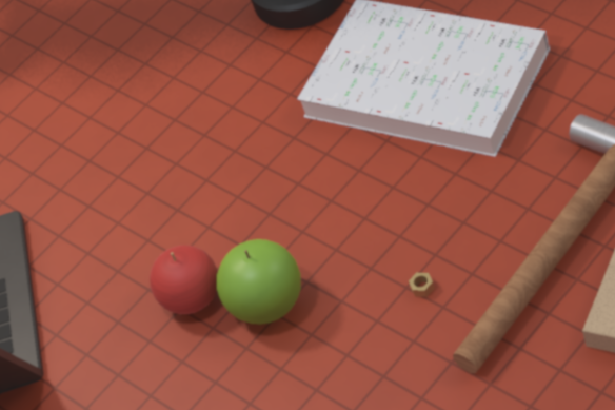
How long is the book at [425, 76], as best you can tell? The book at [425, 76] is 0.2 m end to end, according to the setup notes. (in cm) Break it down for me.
True size = 20.0 cm (given)
Answer: 20.0 cm
